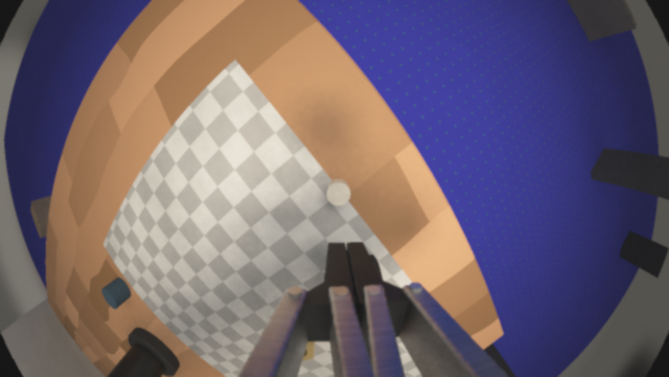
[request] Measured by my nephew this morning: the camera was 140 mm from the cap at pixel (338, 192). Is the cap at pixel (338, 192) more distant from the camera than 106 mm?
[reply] Yes
